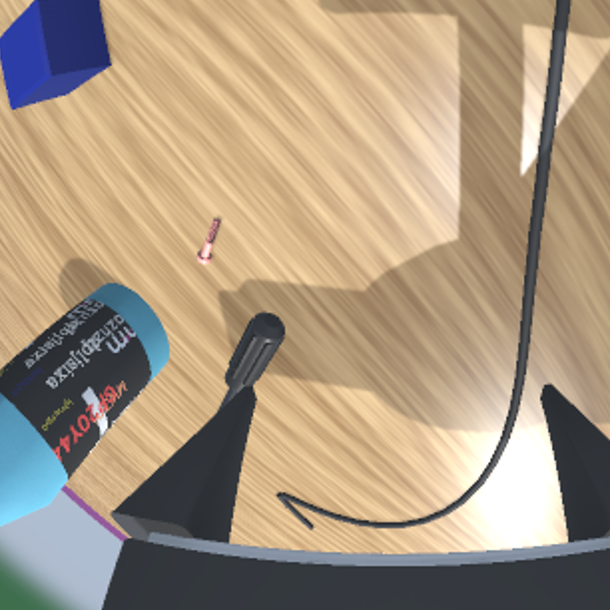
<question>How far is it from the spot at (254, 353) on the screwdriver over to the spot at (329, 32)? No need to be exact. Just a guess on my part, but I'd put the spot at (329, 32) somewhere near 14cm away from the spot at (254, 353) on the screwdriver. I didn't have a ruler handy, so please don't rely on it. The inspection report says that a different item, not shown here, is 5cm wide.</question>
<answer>11cm</answer>
